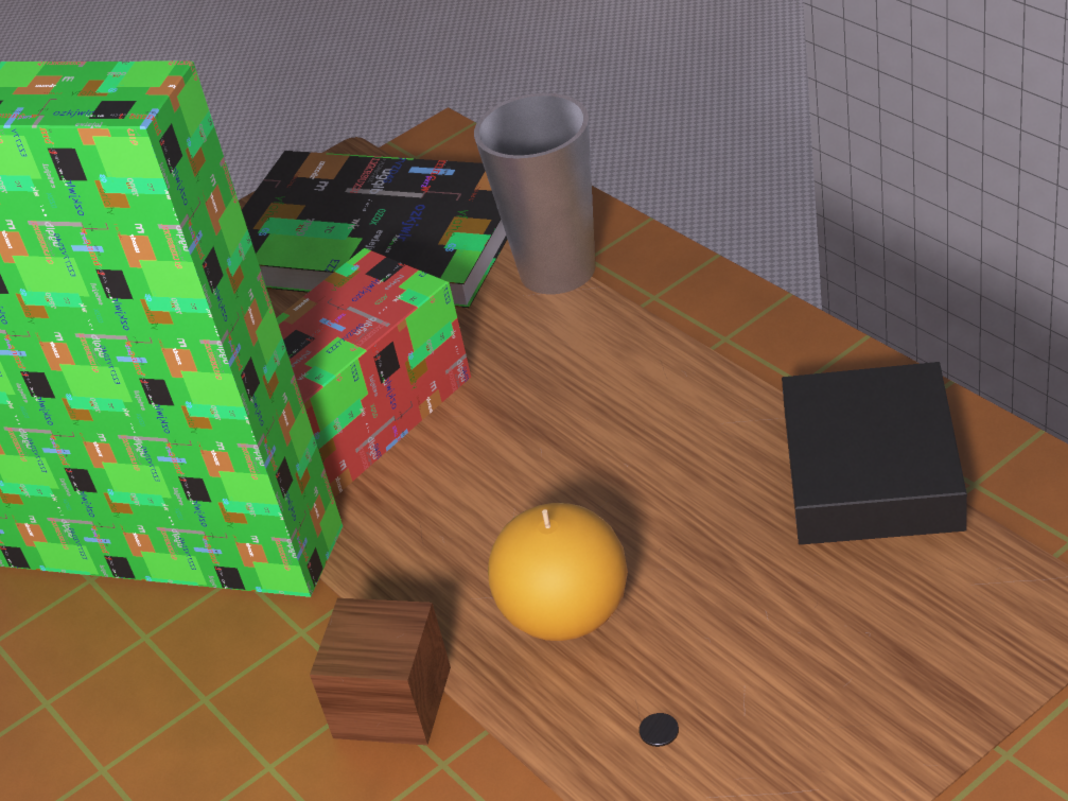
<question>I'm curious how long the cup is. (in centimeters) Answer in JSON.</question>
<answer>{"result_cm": 11.6}</answer>
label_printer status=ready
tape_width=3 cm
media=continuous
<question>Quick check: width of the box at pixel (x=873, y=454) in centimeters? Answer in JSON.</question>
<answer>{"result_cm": 8.2}</answer>
